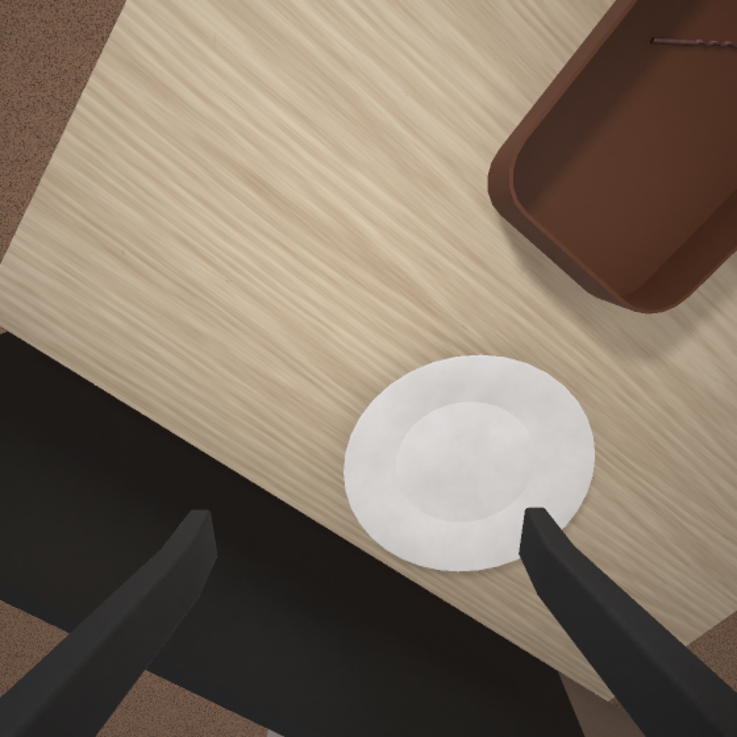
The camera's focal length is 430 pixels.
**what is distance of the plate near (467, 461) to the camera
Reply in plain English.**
The range from the camera to the plate near (467, 461) is 41.8 cm.

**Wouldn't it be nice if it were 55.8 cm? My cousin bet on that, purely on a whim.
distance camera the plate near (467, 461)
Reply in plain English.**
The distance between the lens and the plate near (467, 461) is 41.8 cm.

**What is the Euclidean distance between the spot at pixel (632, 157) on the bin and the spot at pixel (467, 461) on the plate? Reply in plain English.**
As the crow flies, the spot at pixel (632, 157) on the bin to the spot at pixel (467, 461) on the plate is 28.7 cm.

